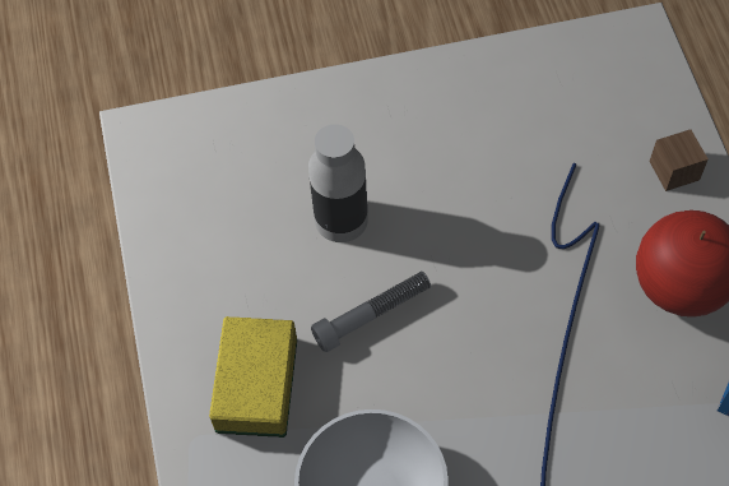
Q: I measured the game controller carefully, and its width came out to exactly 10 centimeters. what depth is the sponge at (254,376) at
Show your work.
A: True span ≈ 5.9 cm
Endpoints: (215, 372), (292, 381)
Span in the image = √((292 - 215)² + (381 - 372)²) = 78 px
Focal length ≈ 1210 px
Distance = focal length · true span / span in the image = 1210 · 5.9 / 78 = 91.5 cm
